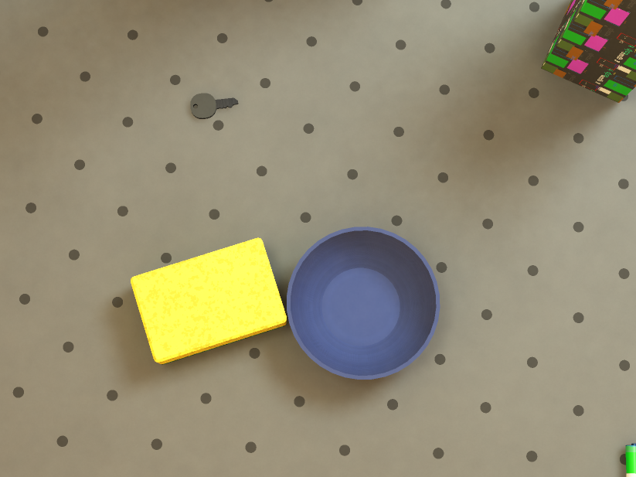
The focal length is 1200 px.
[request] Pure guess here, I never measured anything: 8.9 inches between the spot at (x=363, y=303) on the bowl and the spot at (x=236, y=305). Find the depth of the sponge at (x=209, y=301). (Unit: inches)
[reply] 36.3 inches
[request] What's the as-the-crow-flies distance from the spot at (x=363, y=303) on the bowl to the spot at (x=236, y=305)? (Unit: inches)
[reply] 4.2 inches
